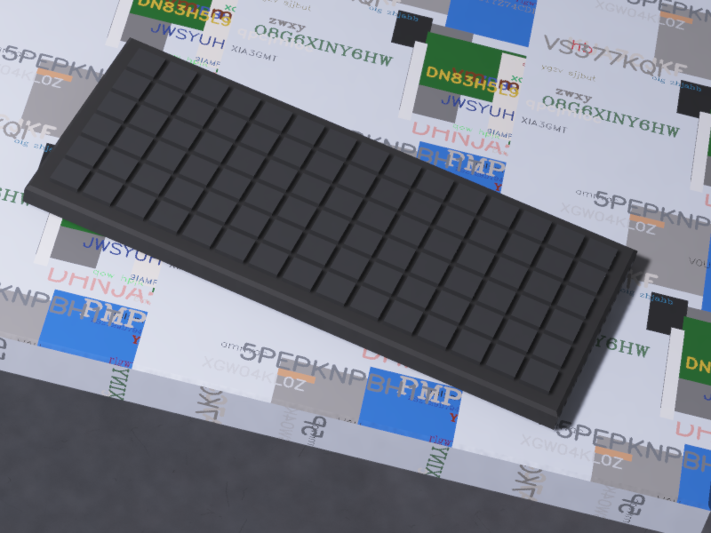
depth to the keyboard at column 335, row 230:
1.6 meters.
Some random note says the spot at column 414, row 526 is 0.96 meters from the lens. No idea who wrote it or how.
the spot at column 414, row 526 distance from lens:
2.64 meters.
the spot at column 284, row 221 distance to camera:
1.6 meters.
